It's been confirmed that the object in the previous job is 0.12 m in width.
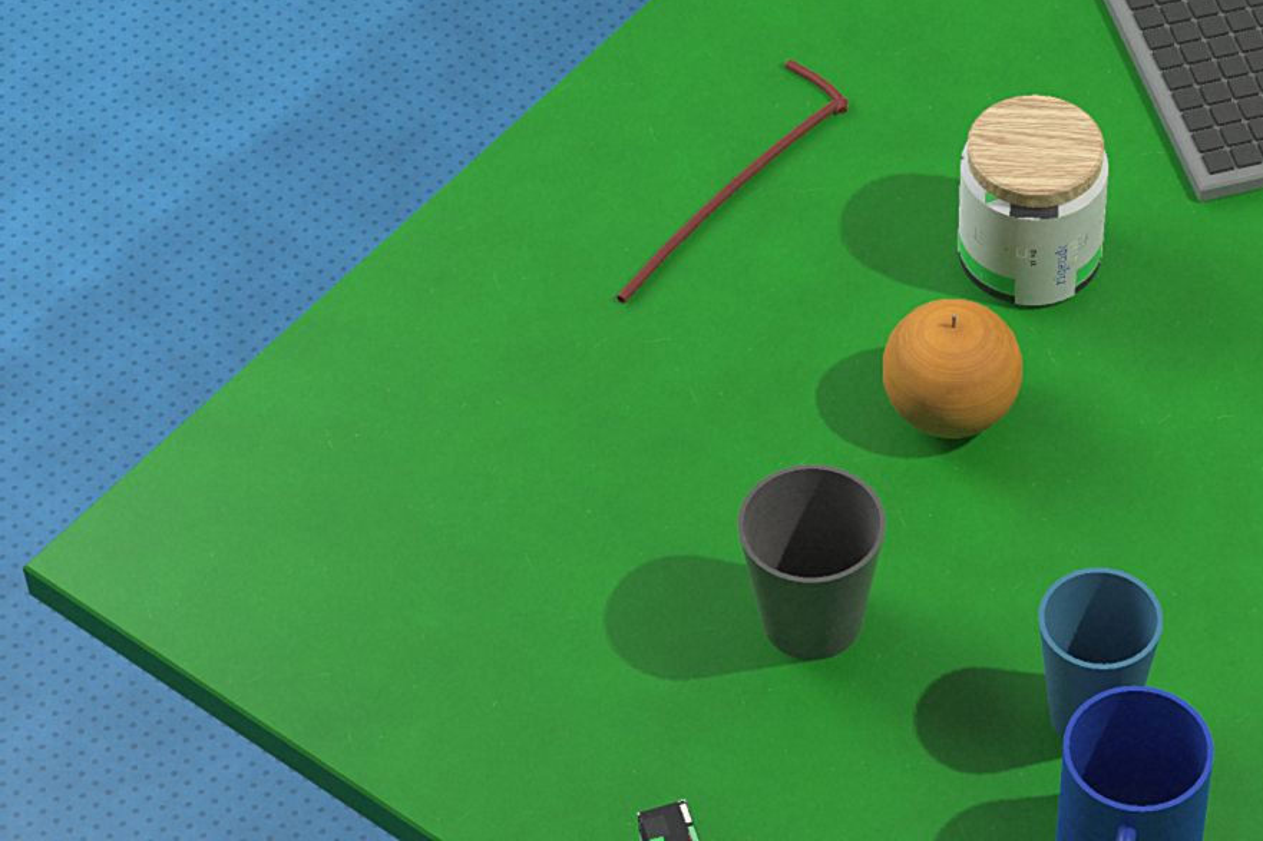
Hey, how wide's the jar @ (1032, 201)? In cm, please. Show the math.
Depth ≈ 229.7 cm
Edge pixels: (959, 197), (1104, 203)
Apparent size = √((1104 − 959)² + (203 − 197)²) = 145 px
Focal length ≈ 3810 px
Actual size = depth × apparent size ÷ focal length = 229.7 × 145 ÷ 3810 = 8.7 cm
